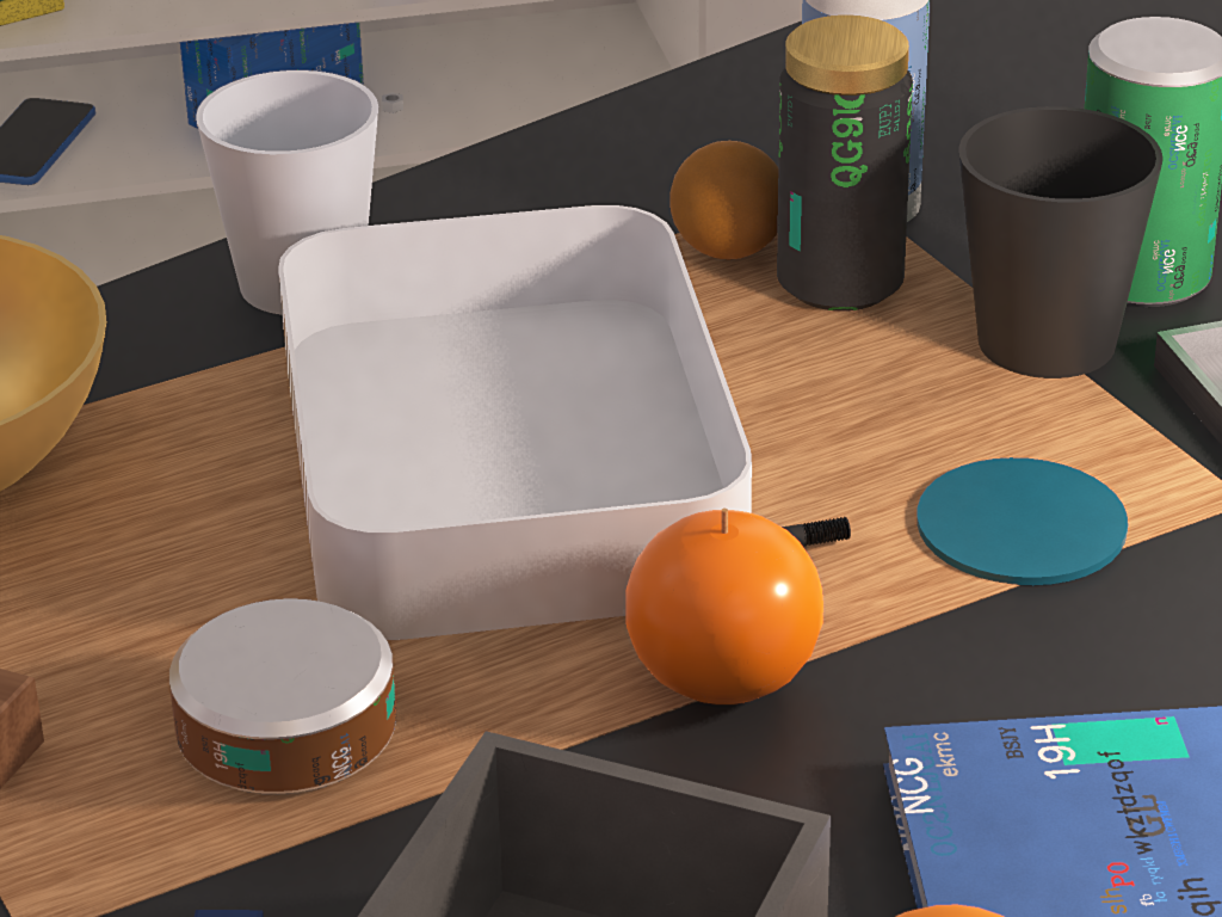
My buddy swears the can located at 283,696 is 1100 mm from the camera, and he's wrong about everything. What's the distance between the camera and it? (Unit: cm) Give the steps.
Actual size ≈ 8.4 cm
Endpoints: (172, 705), (394, 688)
Size in the image = √((394 - 172)² + (705 - 688)²) = 223 px
Focal length ≈ 3060 px
Distance = focal length × actual size / size in the image = 3060 × 8.4 / 223 = 115.3 cm
